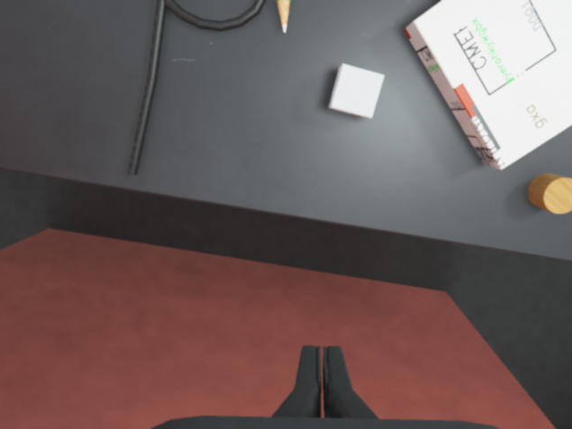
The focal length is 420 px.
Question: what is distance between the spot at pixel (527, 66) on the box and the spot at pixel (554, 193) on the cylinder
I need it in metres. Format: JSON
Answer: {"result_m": 0.094}

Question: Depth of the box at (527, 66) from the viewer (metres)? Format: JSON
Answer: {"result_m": 0.277}

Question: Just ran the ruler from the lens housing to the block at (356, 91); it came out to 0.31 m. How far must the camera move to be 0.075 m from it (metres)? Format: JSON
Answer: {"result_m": 0.235}

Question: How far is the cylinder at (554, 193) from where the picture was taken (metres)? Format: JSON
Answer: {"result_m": 0.329}

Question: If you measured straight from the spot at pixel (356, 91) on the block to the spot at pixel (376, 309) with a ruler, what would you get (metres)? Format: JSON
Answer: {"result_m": 0.736}

